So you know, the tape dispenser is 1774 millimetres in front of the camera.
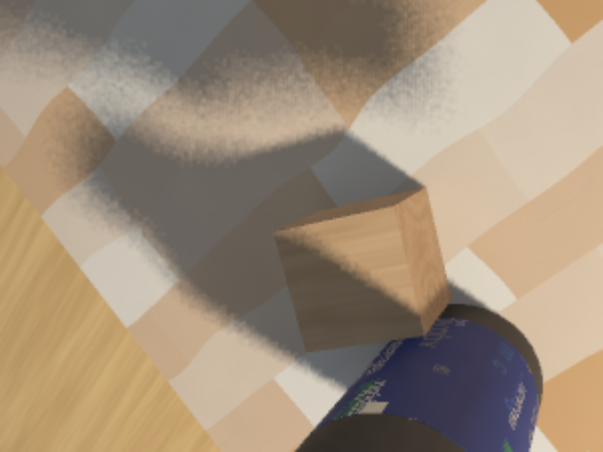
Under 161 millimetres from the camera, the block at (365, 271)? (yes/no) No
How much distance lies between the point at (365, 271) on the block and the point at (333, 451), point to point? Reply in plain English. About 67 millimetres apart.
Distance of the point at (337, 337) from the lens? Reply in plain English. Looks like 207 millimetres.
